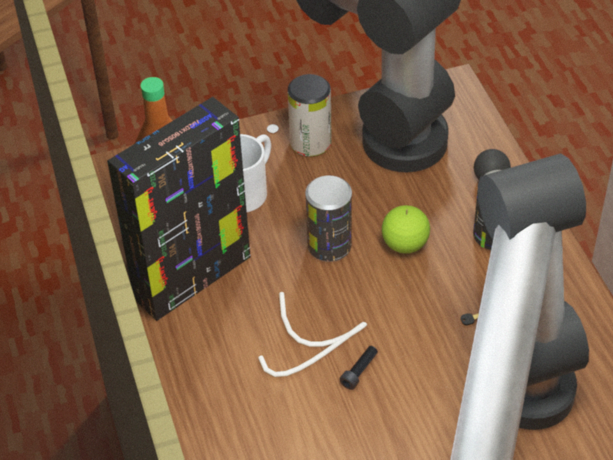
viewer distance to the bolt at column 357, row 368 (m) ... 1.8
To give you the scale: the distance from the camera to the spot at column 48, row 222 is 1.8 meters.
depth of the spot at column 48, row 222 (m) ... 1.8
